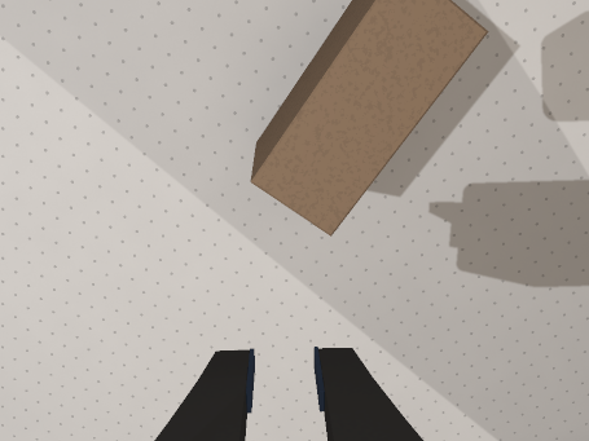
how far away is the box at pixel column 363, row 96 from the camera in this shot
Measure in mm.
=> approximately 173mm
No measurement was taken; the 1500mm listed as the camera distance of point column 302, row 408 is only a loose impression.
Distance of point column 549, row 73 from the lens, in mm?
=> approximately 269mm
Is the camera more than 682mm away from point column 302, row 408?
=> no
